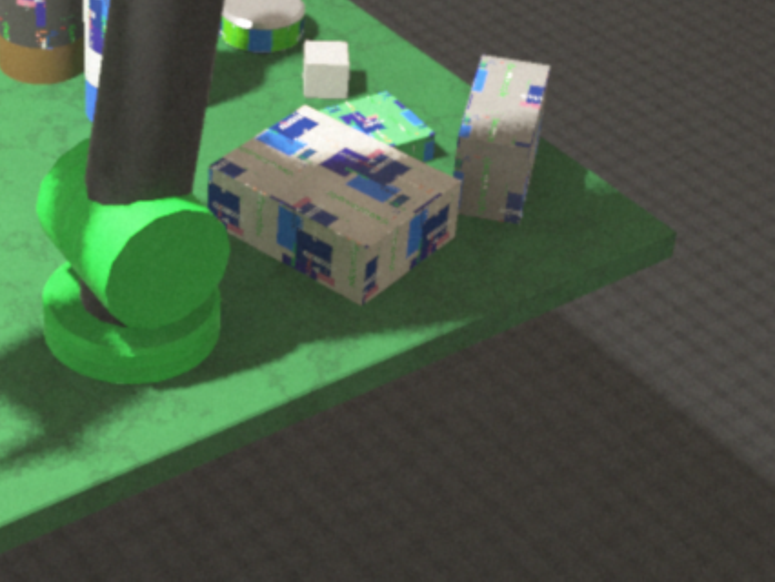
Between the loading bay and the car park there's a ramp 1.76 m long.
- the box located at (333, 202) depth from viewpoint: 1.51 m
